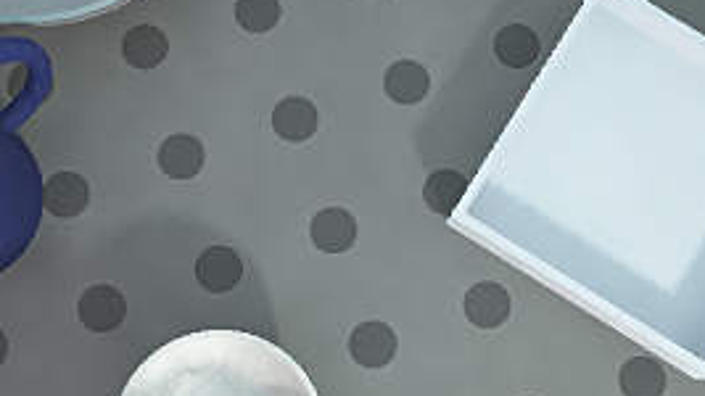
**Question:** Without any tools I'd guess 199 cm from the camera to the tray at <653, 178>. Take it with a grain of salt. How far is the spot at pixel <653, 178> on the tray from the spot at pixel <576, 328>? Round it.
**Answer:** Approximately 8 cm

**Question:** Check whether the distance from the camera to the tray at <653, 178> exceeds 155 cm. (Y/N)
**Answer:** N

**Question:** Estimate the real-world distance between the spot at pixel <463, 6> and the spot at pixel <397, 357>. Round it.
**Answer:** Approximately 17 cm

